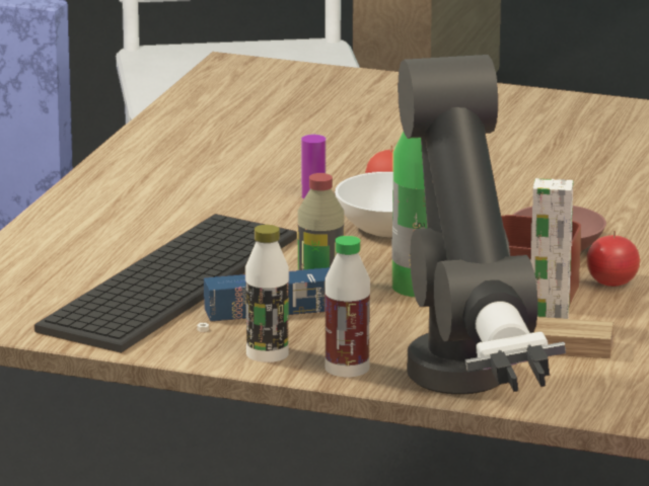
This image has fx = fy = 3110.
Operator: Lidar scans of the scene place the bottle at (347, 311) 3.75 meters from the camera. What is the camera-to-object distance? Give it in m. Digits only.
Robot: 3.75
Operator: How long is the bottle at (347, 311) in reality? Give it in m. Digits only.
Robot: 0.17
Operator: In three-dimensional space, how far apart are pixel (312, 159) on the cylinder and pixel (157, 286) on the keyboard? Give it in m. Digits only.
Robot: 0.4
